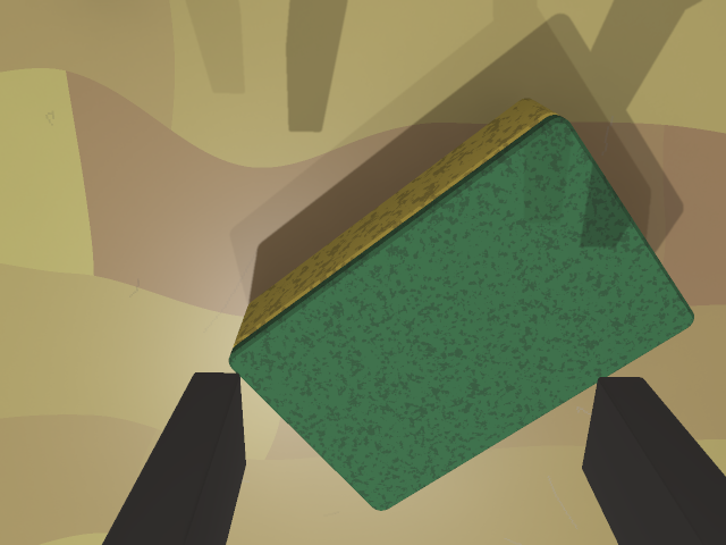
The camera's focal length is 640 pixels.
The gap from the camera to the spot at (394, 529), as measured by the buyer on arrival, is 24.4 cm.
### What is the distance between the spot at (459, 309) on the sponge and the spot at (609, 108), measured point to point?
7.3 cm

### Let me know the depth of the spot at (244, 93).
The camera is 18 cm from the spot at (244, 93).

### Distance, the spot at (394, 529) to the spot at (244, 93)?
I get 16.8 cm.

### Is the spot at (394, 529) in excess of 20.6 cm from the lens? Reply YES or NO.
YES

